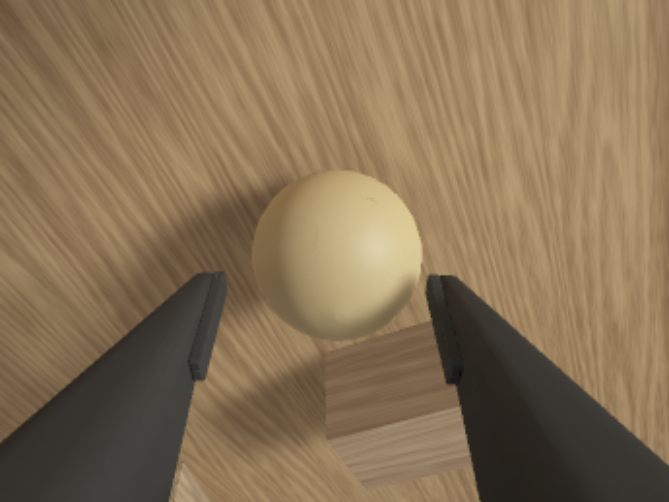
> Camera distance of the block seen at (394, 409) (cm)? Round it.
Approx. 16 cm.
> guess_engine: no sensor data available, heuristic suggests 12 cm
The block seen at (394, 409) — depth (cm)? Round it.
Approx. 16 cm.
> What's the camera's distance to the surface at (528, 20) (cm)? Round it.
Approx. 11 cm.
